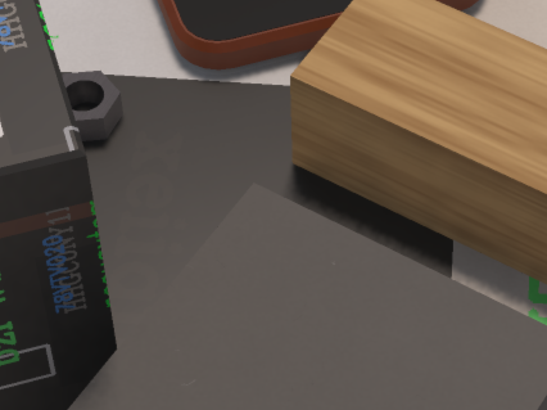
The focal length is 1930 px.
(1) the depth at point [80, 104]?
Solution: 397 millimetres
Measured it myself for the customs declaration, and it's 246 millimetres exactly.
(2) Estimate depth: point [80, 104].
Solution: 246 millimetres
